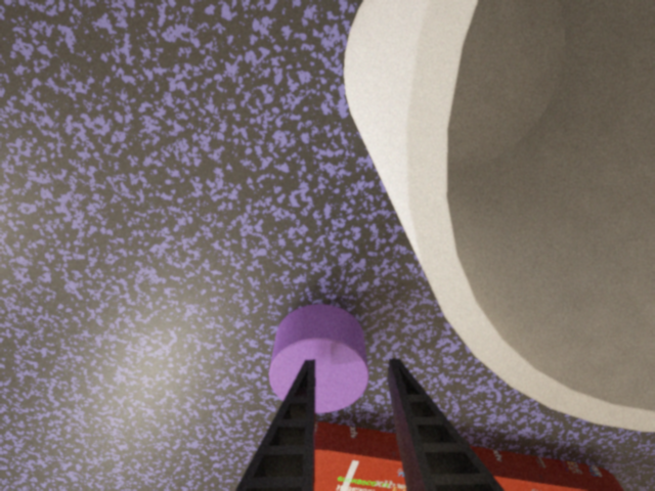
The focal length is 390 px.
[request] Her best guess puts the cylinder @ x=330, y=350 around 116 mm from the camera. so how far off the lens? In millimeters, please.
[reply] 139
